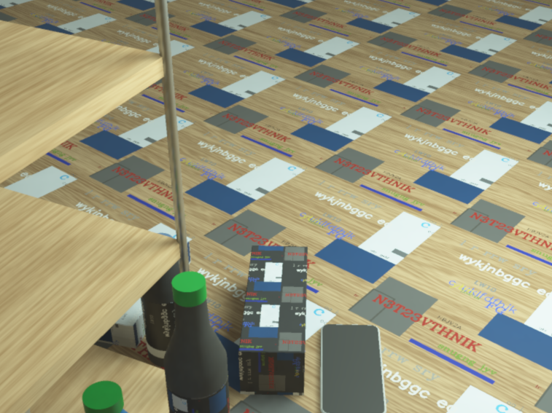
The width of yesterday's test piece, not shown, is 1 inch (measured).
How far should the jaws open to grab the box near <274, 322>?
About 2.8 inches.

